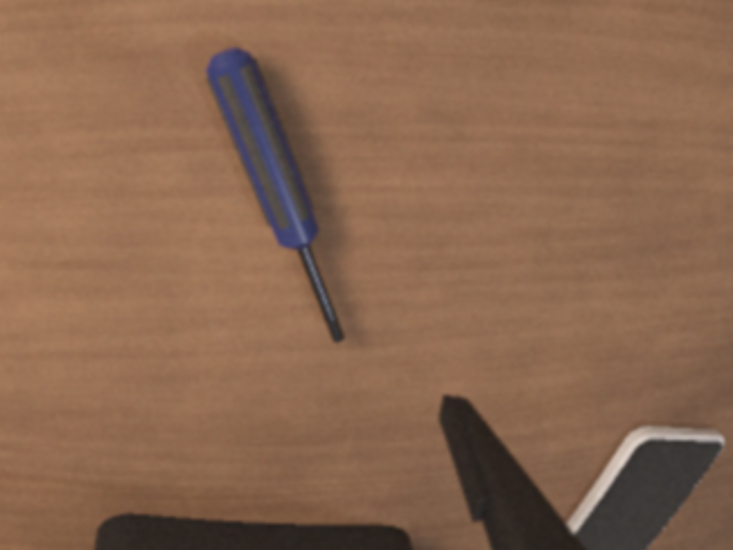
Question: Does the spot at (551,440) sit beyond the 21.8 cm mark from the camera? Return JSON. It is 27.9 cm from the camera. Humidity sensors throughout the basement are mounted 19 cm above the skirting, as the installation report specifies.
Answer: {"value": true}

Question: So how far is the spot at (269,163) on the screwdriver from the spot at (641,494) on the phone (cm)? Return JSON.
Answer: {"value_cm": 25.9}

